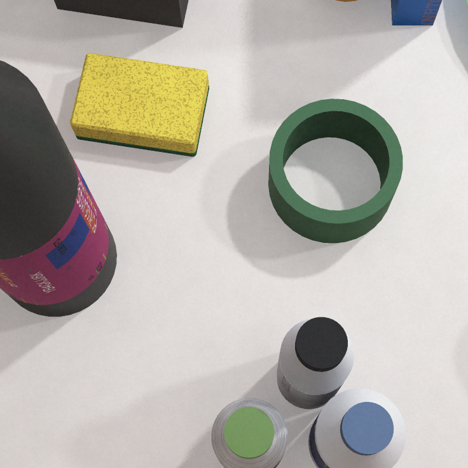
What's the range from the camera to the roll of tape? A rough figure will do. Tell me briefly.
Its depth is about 68 centimeters.
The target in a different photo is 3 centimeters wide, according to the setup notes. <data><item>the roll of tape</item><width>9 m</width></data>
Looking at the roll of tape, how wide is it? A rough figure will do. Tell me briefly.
About 9 centimeters, going by the photo. Is 9 m a typo?
